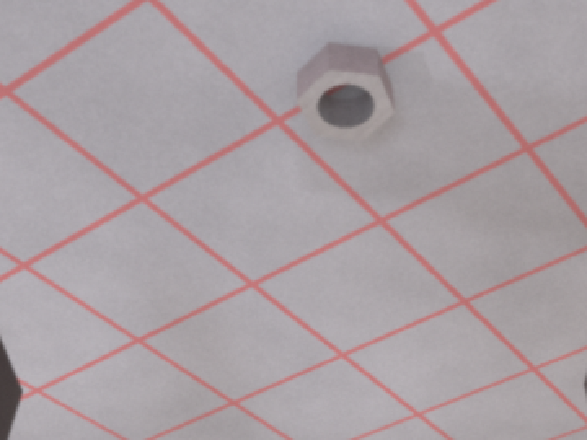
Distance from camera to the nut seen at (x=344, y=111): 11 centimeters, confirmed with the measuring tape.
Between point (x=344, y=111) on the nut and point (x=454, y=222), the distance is 2.7 centimeters.
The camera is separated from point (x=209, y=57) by 10.7 centimeters.
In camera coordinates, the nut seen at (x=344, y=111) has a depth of 11 centimeters.
